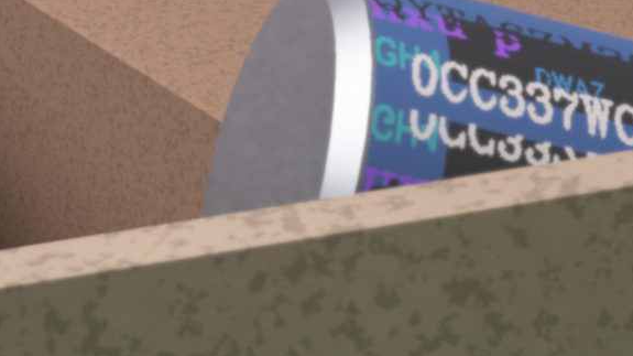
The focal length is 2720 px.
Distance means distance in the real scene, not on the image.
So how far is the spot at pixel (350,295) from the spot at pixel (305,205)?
0.016 m
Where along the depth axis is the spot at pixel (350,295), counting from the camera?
0.388 m
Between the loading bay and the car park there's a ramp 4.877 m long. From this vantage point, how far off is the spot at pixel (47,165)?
0.577 m
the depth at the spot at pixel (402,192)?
0.397 m
